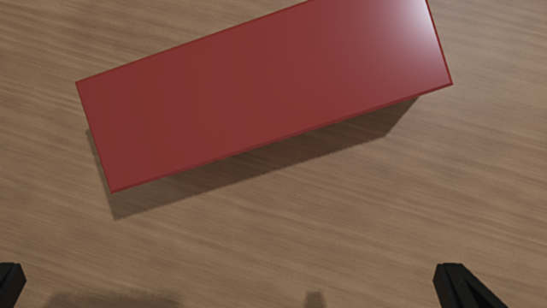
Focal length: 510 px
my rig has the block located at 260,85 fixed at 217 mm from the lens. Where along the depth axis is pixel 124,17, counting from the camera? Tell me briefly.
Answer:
303 mm.
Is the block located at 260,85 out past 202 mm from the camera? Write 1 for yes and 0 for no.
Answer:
1
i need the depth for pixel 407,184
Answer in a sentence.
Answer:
The depth is 291 mm.
